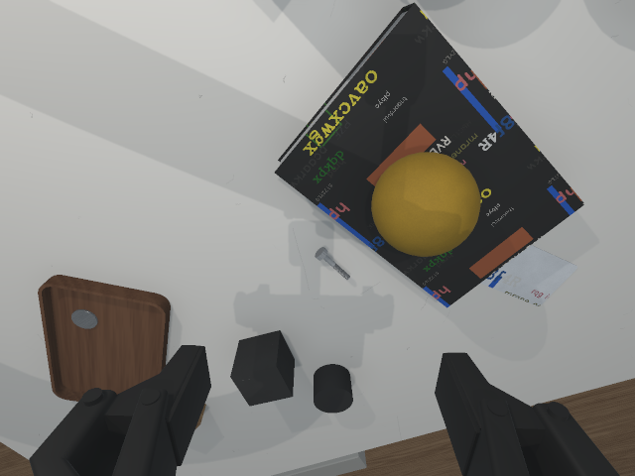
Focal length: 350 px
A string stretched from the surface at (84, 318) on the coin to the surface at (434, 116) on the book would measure 366 mm.
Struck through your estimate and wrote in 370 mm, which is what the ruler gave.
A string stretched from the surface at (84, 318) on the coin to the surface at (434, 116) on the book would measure 370 mm.
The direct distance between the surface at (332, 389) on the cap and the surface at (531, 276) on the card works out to 229 mm.
